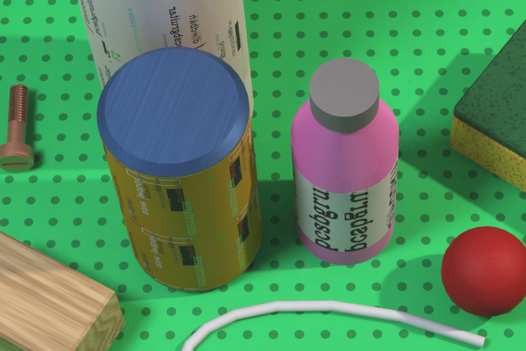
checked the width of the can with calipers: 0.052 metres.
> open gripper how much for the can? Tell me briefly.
0.052 metres
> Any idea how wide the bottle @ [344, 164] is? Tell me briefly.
0.038 metres wide.
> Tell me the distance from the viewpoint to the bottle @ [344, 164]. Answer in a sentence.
That's 0.521 metres.
